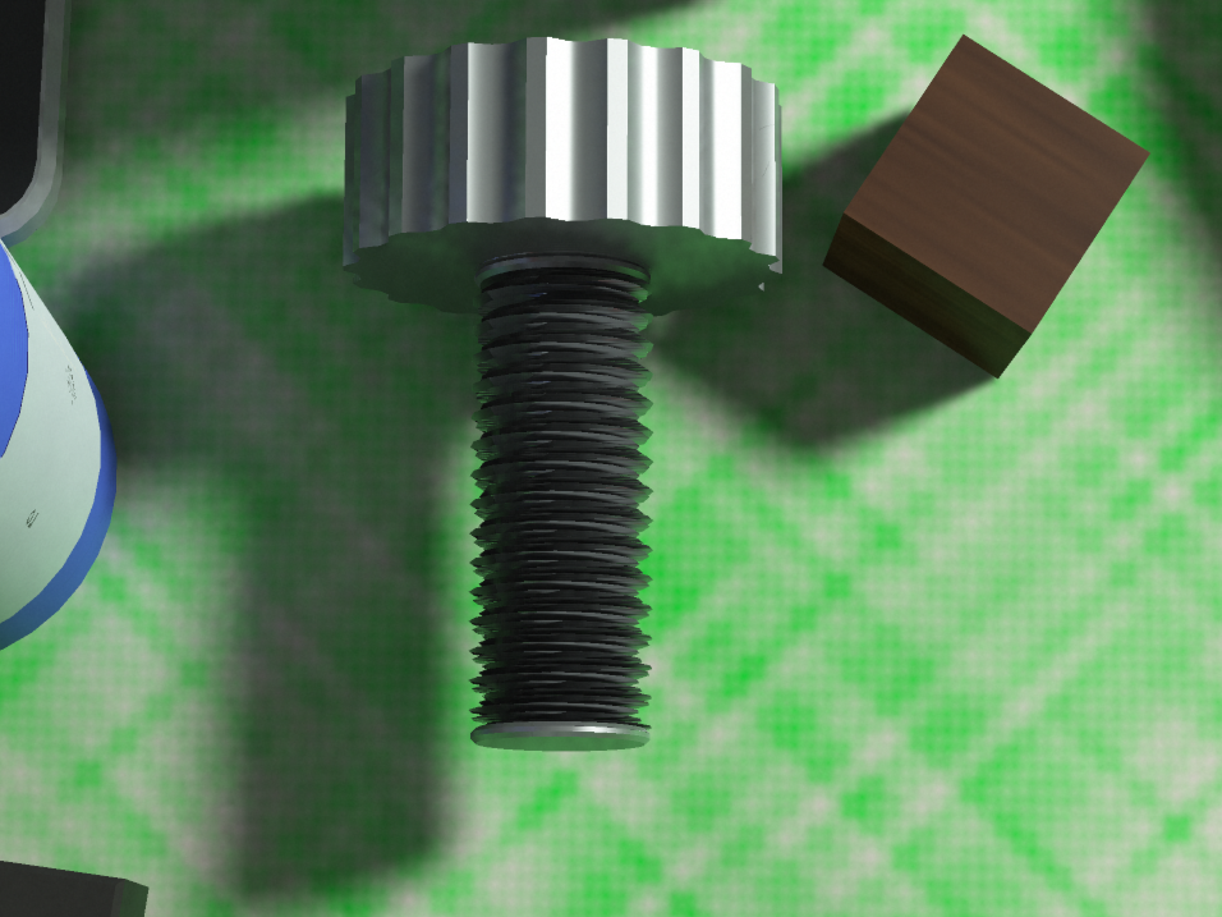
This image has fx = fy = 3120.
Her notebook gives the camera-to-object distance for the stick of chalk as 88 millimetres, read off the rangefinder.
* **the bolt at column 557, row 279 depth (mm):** 333
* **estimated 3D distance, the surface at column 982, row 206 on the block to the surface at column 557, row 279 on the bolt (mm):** 48
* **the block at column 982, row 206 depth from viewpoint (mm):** 342
